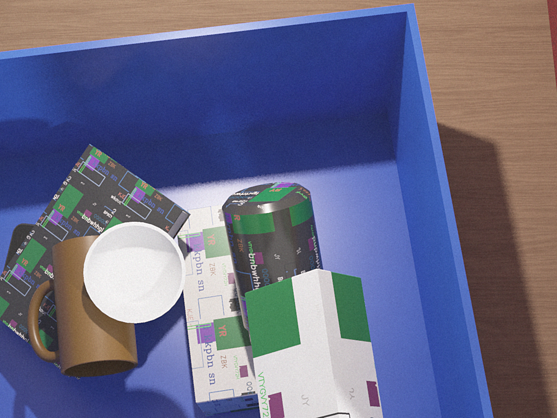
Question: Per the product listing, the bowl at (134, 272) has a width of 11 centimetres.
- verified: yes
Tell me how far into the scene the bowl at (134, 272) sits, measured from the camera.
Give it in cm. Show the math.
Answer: True size = 11.0 cm (as stated)
Edge pixels: (83, 272), (185, 272)
Size in pixels = 185 - 83 = 102 px
Focal length ≈ 1300 px
Distance from the camera = focal length × true size / size in pixels = 1300 × 11.0 / 102 = 140.2 cm
